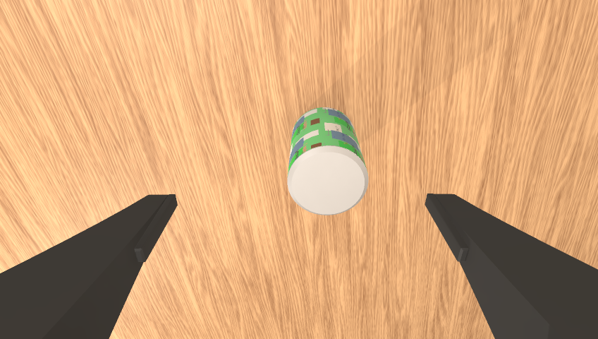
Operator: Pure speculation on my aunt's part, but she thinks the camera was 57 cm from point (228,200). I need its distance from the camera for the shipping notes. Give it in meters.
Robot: 0.45
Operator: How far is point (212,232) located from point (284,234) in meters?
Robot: 0.102
